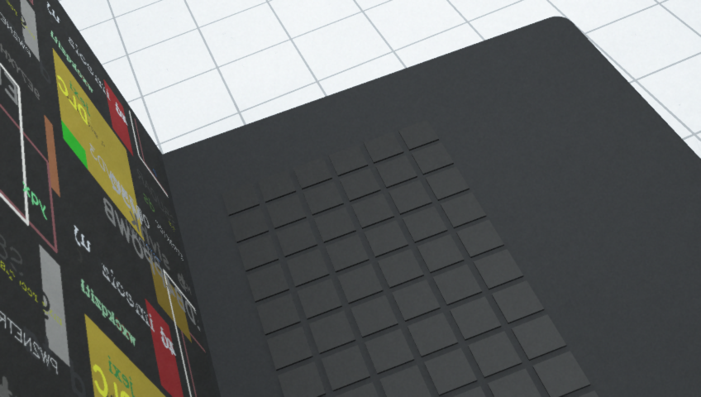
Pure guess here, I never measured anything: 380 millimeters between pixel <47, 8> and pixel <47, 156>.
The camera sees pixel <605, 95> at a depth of 428 millimeters.
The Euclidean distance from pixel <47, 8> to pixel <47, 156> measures 113 millimeters.
